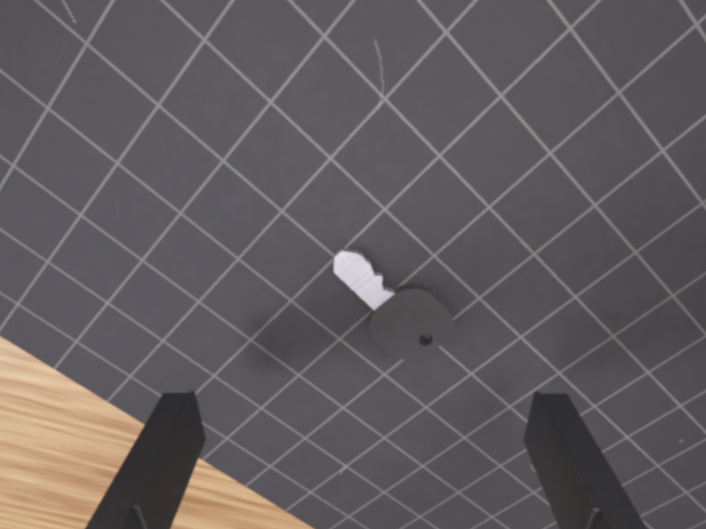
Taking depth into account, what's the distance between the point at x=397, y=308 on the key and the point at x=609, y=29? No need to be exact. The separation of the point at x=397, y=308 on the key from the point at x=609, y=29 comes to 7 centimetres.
7 centimetres
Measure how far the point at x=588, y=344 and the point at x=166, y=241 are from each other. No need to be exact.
11 centimetres
